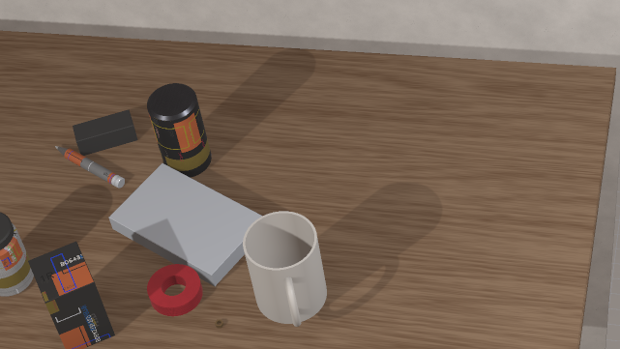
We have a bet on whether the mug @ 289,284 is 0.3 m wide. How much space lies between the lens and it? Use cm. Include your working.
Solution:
Actual size ≈ 8.7 cm
Edge pixels: (250, 278), (321, 260)
Size in pixels = √((321 - 250)² + (278 - 260)²) = 73 px
Focal length ≈ 1510 px
Distance = focal length · actual size / size in pixels = 1510 · 8.7 / 73 = 180.0 cm
